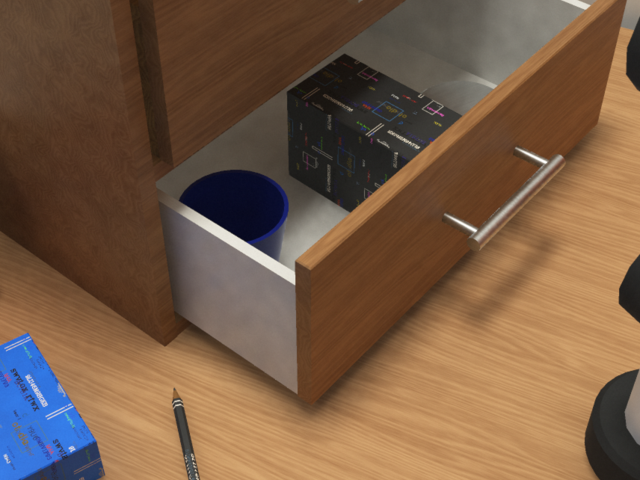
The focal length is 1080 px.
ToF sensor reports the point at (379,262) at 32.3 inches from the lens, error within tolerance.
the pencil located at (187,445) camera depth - 32.7 inches
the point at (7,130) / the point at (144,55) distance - 8 inches
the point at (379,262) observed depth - 32.3 inches
